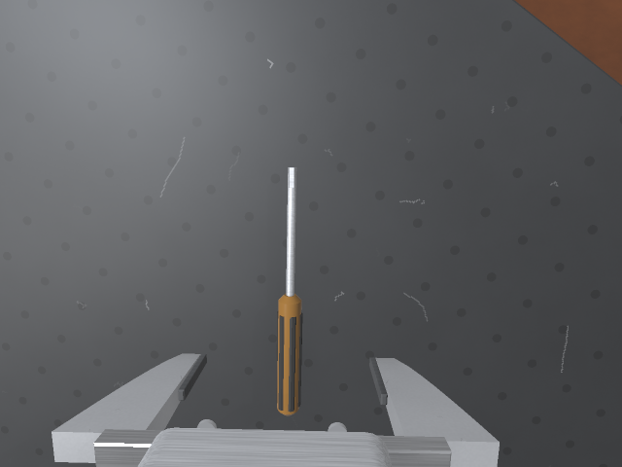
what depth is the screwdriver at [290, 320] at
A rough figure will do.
approximately 18 centimeters
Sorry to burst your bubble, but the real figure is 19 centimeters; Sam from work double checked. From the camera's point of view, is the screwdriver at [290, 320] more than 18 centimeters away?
yep
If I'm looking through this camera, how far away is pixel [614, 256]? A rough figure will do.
approximately 19 centimeters
